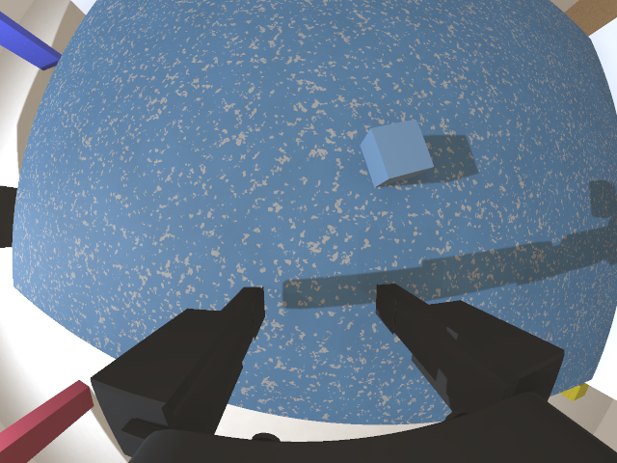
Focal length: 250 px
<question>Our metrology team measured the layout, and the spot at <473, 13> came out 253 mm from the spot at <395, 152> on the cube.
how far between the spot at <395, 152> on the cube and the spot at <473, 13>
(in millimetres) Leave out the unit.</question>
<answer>253</answer>
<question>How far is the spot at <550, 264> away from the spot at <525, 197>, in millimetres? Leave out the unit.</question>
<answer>81</answer>
